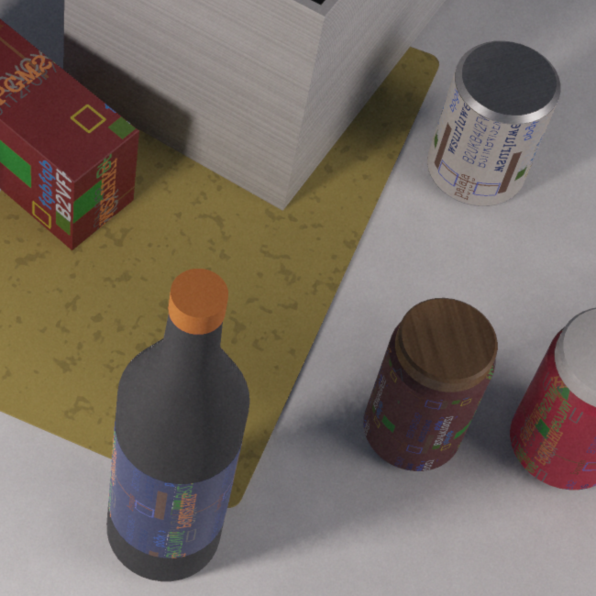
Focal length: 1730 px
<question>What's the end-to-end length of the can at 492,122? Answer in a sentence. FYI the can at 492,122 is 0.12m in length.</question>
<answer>The answer is 0.12m.</answer>
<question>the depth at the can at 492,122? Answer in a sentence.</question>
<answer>That's 1.164m.</answer>
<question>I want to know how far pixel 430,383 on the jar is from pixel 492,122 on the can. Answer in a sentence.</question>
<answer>It comes to 0.22m.</answer>
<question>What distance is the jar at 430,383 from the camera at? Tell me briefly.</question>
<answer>1.04m from the camera.</answer>
